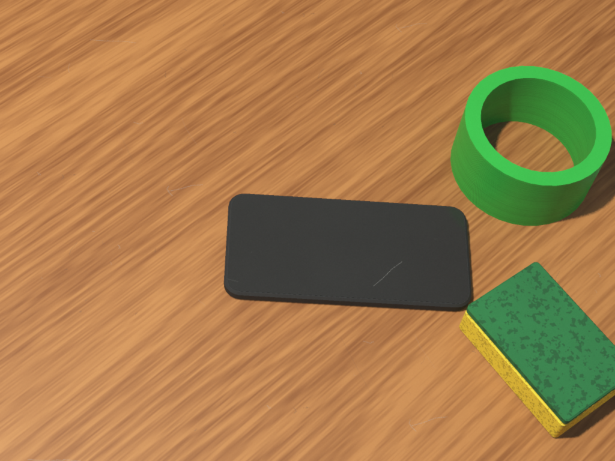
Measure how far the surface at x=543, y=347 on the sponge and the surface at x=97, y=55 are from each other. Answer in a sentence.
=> Taking depth into account, the surface at x=543, y=347 on the sponge and the surface at x=97, y=55 are 36.5 cm apart.
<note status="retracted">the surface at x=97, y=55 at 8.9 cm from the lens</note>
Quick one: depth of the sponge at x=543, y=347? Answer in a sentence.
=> In camera coordinates, the sponge at x=543, y=347 has a depth of 68.7 cm.
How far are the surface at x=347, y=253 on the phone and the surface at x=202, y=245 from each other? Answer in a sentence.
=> The segment joining the surface at x=347, y=253 on the phone and the surface at x=202, y=245 has a length of 9.2 cm.
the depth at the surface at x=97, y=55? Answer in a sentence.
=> The distance between the lens and the surface at x=97, y=55 is 80.8 cm.
